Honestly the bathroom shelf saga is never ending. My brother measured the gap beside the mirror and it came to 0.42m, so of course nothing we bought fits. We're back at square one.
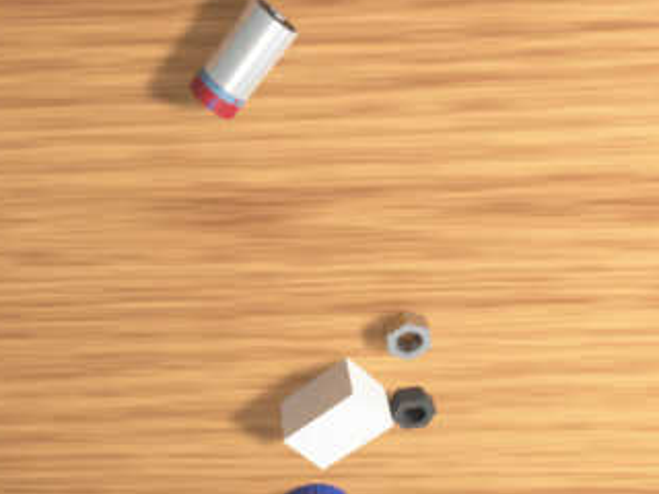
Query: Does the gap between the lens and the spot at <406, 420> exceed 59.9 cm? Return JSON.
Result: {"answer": false}
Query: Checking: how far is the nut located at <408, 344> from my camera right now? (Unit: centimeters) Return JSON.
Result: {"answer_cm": 43.5}
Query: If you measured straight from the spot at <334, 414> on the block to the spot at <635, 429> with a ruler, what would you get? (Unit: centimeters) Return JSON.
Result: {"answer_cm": 22.3}
